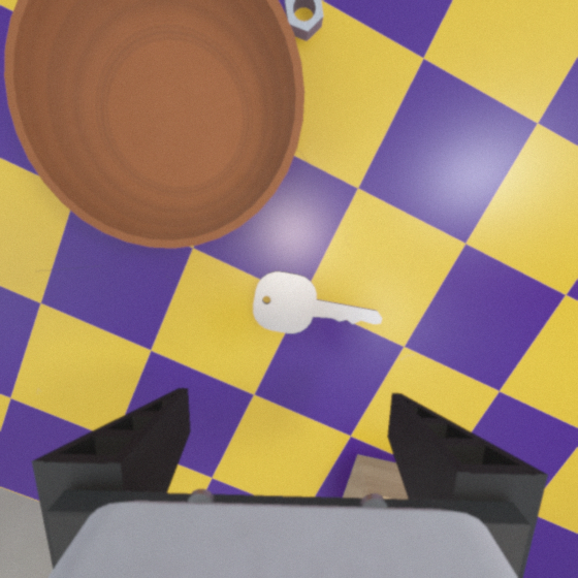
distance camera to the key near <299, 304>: 140 mm.
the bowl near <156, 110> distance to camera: 122 mm.
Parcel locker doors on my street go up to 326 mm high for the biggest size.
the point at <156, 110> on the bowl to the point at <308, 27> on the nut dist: 65 mm.
